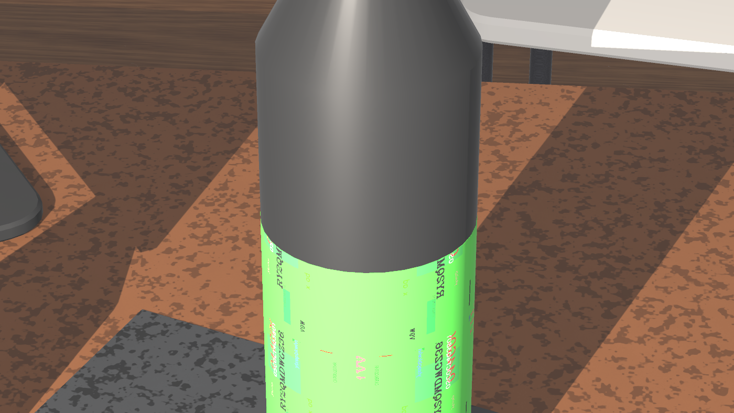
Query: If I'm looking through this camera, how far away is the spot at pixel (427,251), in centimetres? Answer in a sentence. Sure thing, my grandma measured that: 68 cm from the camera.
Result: The z-distance from the camera to the spot at pixel (427,251) is 68 cm.
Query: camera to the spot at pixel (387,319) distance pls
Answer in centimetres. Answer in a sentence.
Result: The spot at pixel (387,319) is at a depth of 68.8 cm.
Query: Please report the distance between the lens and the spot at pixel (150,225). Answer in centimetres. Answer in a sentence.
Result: The distance between the lens and the spot at pixel (150,225) is 95.3 cm.
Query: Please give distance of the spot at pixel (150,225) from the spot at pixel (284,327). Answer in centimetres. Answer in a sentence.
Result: Going straight from the spot at pixel (150,225) to the spot at pixel (284,327) covers 26 cm.
